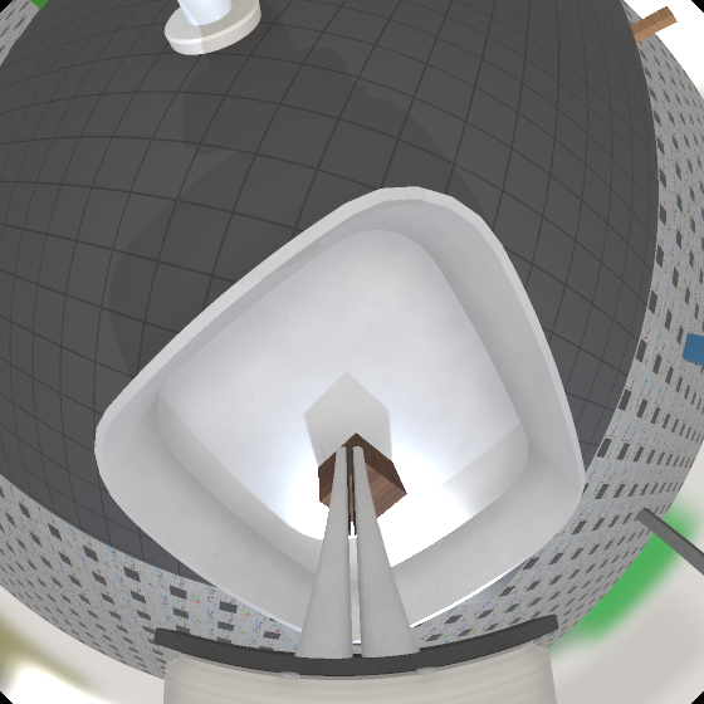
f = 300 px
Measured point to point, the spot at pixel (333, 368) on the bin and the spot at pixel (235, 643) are 2424 mm apart.
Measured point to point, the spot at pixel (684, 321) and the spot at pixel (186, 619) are 3965 mm apart.
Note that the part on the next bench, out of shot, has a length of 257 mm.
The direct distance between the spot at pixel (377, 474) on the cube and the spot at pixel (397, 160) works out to 228 mm.
